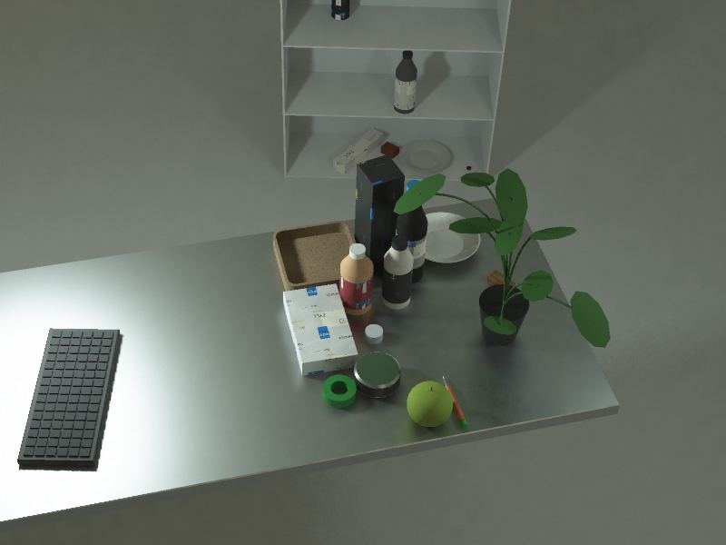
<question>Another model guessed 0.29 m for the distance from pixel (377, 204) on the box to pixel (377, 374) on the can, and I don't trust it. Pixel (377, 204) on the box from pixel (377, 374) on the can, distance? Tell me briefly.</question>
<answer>0.34 m or so.</answer>
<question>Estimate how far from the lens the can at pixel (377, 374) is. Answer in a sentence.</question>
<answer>That's 2.16 m.</answer>
